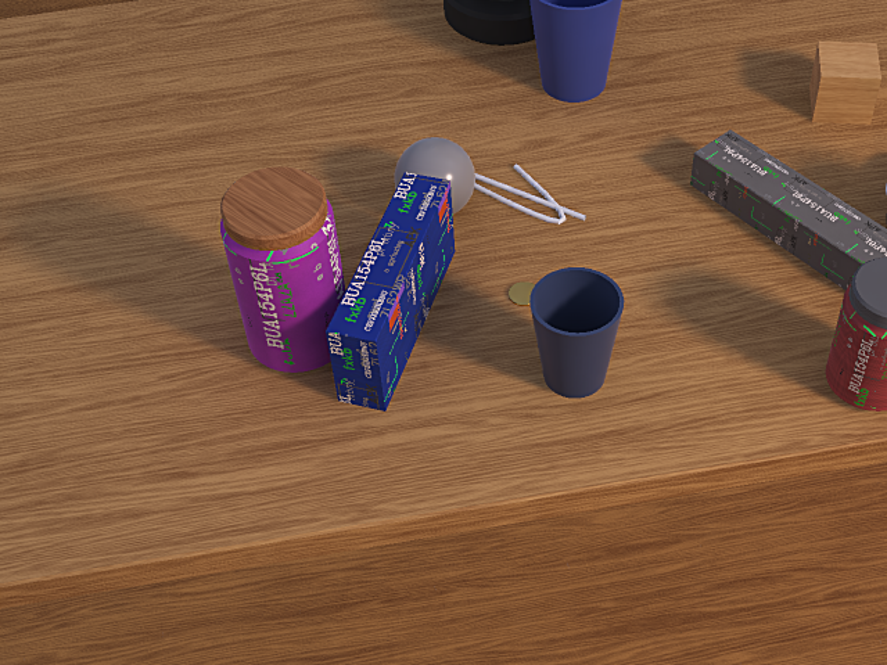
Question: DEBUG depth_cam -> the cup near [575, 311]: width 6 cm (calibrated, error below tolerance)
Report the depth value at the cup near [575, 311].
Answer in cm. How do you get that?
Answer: True span ≈ 6.0 cm (given)
Opposite edges: (534, 321), (613, 342)
Span in pixels = √((613 − 534)² + (342 − 321)²) = 82 px
Focal length ≈ 1330 px
Depth = focal length × true span / span in pixels = 1330 × 6.0 / 82 = 97.3 cm
